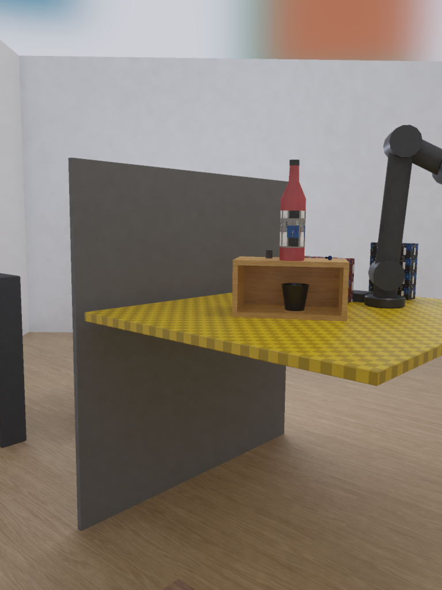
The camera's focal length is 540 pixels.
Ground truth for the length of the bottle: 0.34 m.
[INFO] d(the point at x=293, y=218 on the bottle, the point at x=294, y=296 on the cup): 0.28 m
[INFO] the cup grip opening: 0.08 m
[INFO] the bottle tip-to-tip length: 0.34 m
